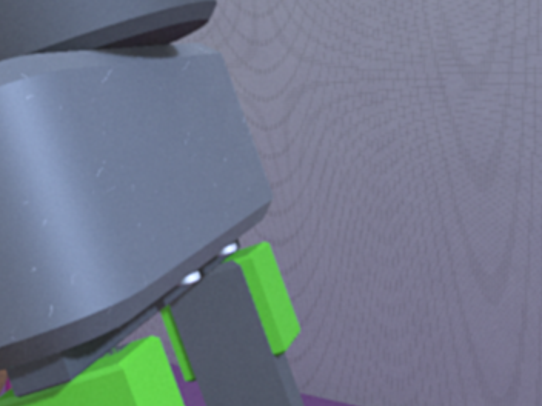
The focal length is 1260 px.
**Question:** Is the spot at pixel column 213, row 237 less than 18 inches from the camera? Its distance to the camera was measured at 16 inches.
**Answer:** Yes.

